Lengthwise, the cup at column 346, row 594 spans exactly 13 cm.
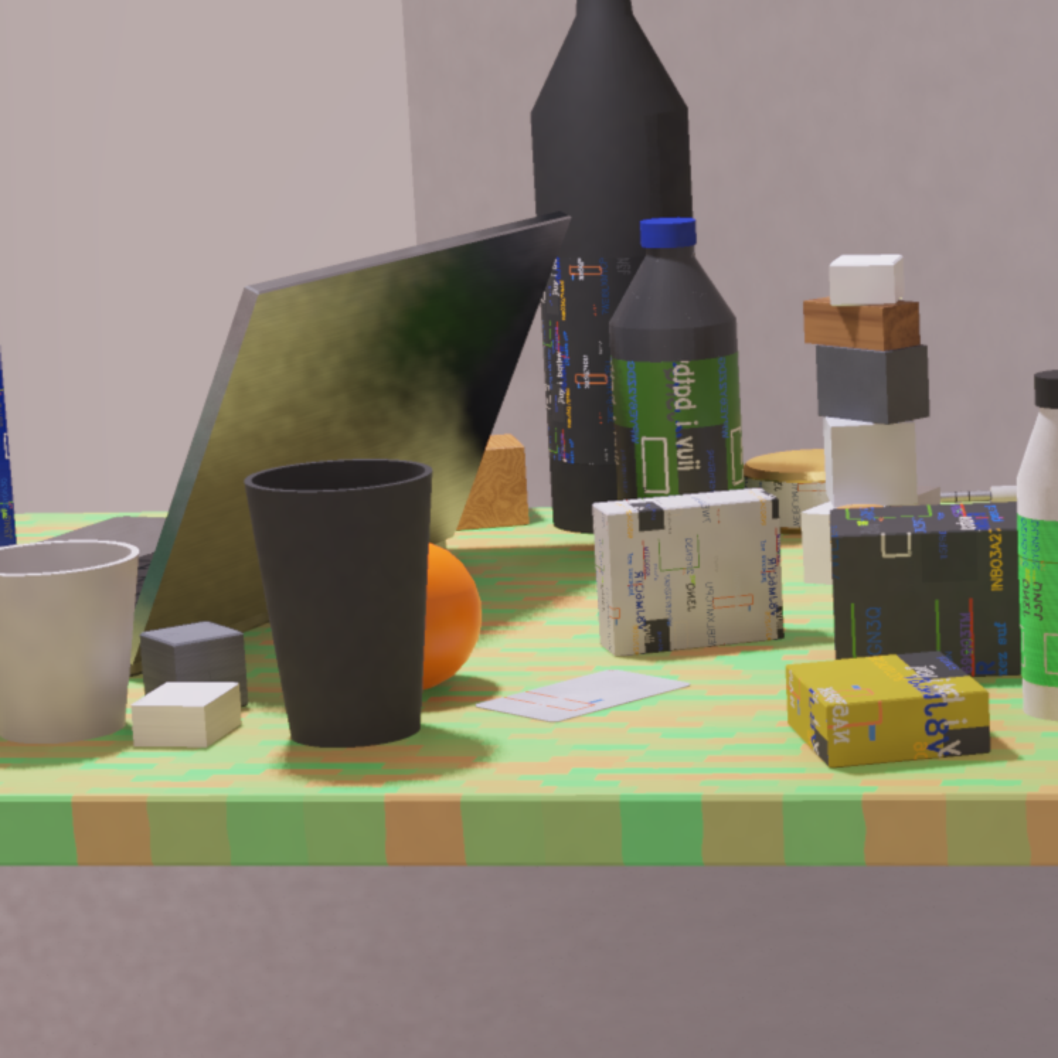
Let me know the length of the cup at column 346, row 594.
13 cm
